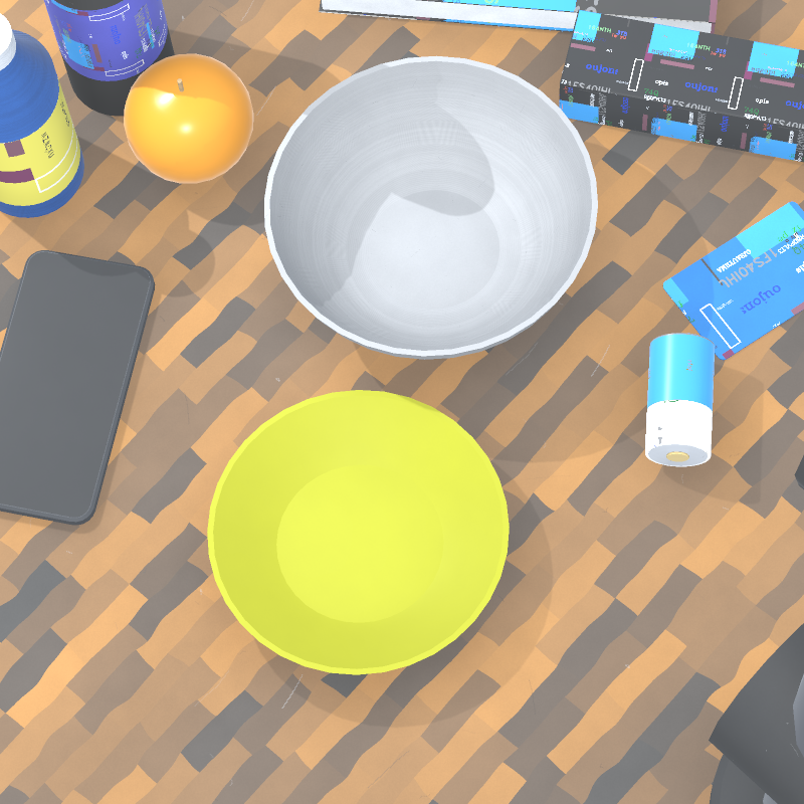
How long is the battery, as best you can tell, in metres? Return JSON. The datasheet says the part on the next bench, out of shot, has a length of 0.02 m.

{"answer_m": 0.07}

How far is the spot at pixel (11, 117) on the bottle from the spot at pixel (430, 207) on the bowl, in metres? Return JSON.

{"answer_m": 0.23}

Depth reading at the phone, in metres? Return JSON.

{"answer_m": 1.49}

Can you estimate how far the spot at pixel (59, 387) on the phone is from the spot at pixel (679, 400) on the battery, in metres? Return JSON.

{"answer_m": 0.32}

